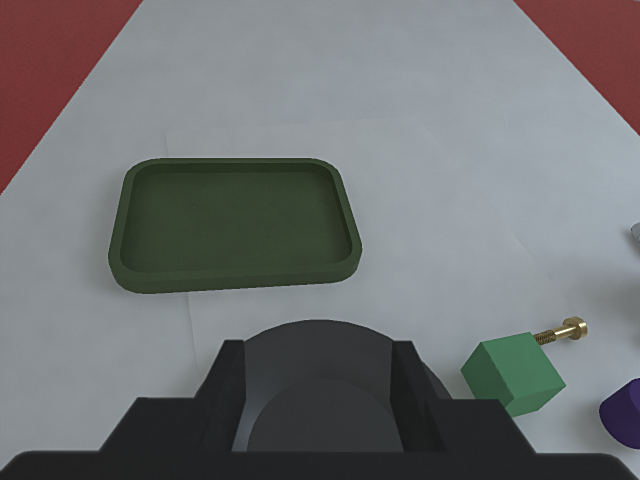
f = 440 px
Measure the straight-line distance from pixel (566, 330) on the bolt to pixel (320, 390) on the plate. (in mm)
174
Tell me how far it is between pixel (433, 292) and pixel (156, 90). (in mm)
359
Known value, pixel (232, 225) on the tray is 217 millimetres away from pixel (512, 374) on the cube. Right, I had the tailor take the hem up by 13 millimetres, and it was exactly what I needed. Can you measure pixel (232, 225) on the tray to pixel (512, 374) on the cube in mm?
217
